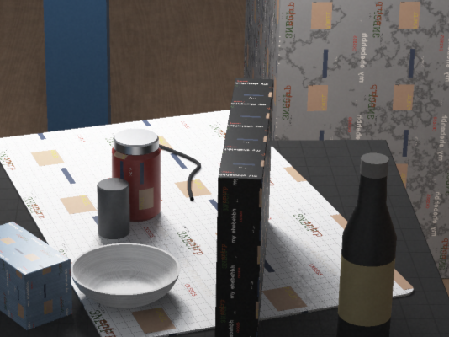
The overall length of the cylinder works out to 0.08 meters.
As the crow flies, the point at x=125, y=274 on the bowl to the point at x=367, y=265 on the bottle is 0.34 meters.
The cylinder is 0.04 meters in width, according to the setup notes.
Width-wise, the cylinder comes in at 0.04 meters.
